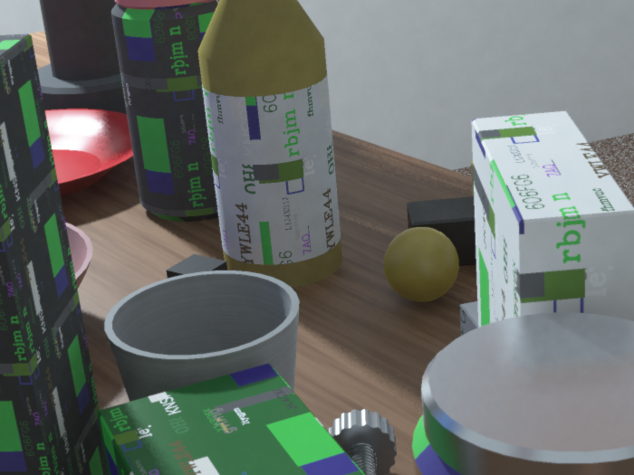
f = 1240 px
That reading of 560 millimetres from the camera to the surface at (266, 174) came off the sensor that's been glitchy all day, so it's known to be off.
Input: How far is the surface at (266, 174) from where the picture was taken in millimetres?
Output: 663 millimetres
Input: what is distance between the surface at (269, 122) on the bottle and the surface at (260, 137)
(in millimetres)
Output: 9 millimetres
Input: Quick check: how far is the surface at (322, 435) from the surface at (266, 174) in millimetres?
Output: 269 millimetres
